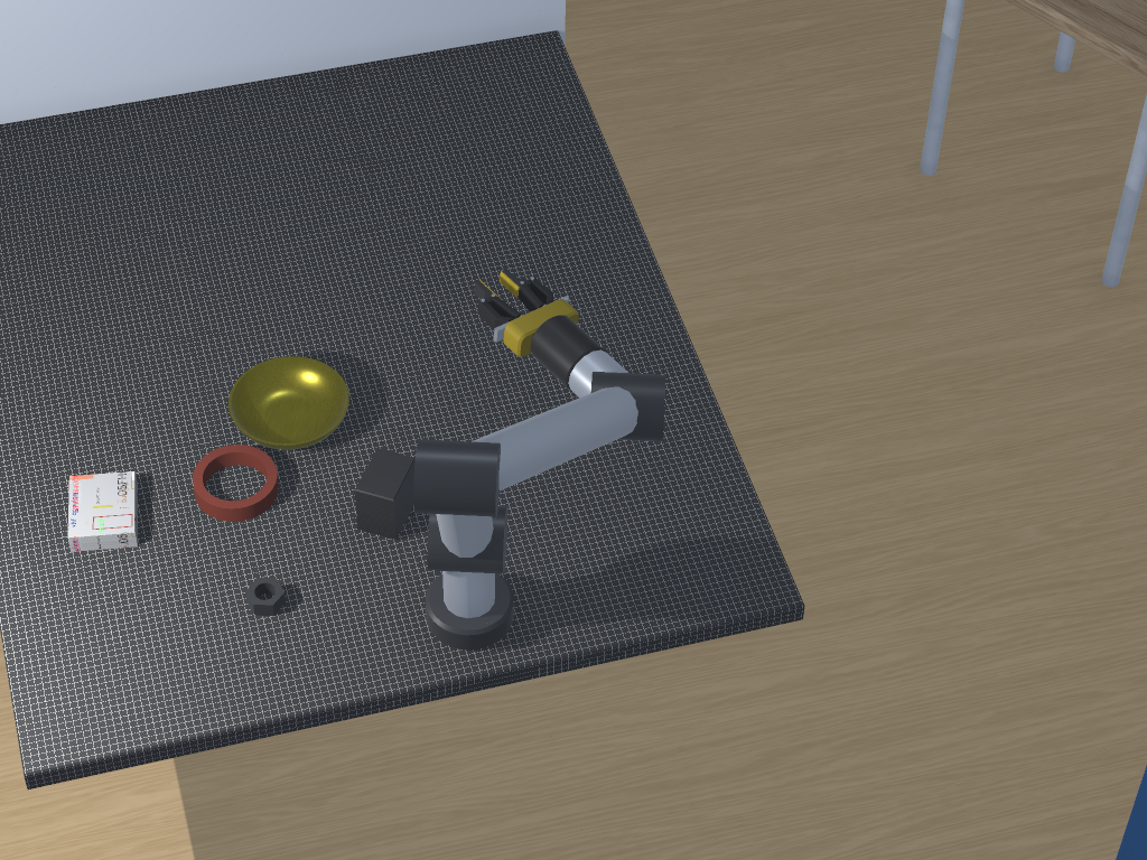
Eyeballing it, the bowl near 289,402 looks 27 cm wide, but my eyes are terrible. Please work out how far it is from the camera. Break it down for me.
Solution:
Physical size ≈ 14.3 cm
Endpoints: (229, 403), (347, 403)
Size in the image = 347 - 229 = 118 px
Focal length ≈ 2520 px
Depth = focal length × physical size / size in the image = 2520 × 14.3 / 118 = 305.4 cm
